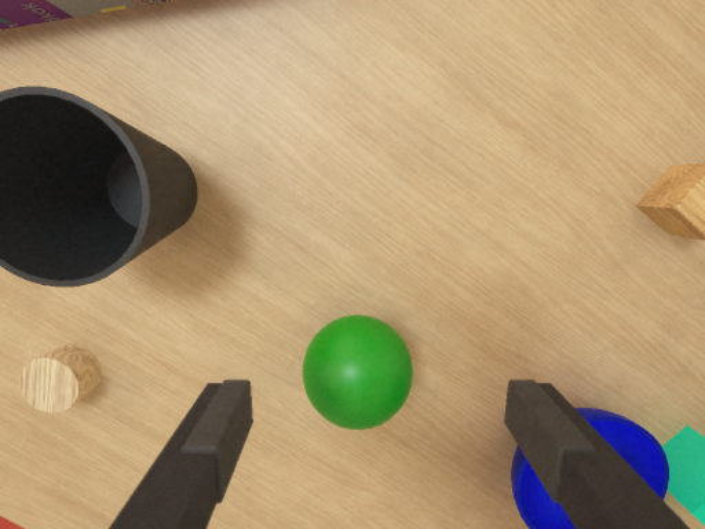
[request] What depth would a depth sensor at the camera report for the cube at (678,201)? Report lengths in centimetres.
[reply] 22
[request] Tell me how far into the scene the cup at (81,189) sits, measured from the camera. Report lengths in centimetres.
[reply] 22.2
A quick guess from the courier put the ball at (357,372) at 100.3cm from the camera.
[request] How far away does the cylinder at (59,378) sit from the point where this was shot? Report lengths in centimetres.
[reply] 24.5
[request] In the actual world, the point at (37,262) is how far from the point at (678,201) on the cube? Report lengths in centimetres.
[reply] 33.4
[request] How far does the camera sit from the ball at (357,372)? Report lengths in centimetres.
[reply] 20.3
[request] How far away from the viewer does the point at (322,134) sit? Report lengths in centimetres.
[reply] 23.9
